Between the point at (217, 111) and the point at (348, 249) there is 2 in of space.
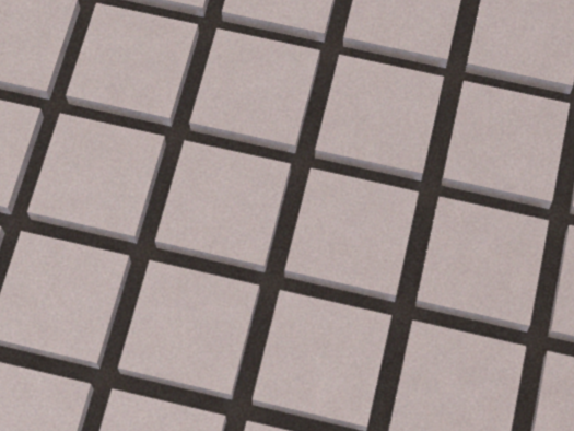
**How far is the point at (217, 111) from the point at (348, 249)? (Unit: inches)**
2

